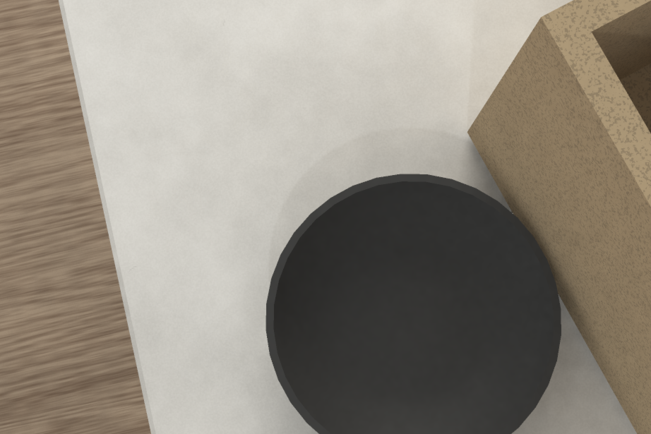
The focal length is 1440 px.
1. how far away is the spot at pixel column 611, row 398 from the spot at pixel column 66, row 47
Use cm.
~79.6 centimetres
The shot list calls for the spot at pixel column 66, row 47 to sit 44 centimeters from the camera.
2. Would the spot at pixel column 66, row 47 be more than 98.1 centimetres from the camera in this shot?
yes
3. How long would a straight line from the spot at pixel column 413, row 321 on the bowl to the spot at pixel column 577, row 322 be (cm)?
~6.4 centimetres
